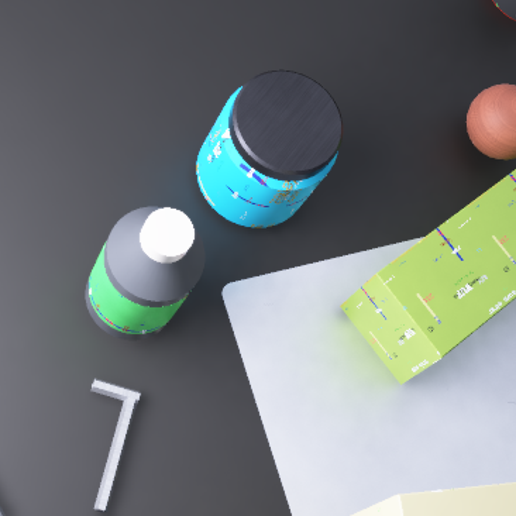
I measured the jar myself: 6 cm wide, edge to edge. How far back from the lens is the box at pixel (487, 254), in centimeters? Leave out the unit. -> 66
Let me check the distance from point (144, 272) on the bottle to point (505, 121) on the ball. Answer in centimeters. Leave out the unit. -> 24
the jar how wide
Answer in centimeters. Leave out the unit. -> 6
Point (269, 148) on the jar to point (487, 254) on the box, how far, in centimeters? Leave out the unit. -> 13
